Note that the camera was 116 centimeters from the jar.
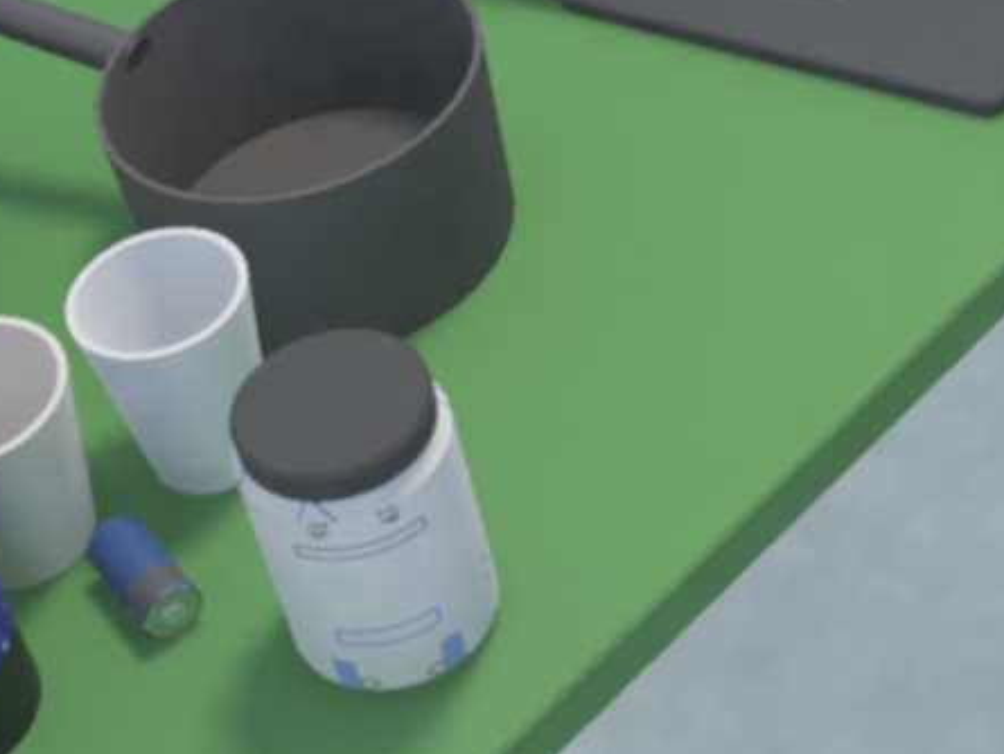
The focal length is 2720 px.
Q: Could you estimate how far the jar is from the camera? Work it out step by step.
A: Distance from the camera ≈ 116.0 cm (given)
So the depth is 116.0 cm.
